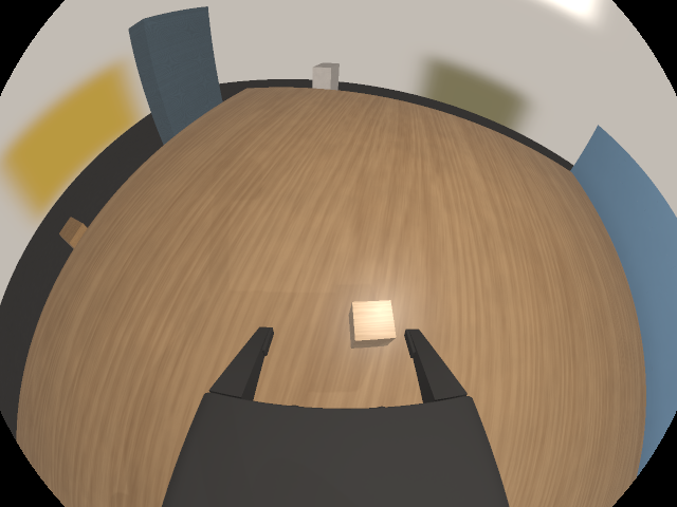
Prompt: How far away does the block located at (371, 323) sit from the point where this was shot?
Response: ~16.4 cm

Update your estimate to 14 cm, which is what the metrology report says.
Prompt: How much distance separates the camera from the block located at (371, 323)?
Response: 14 cm

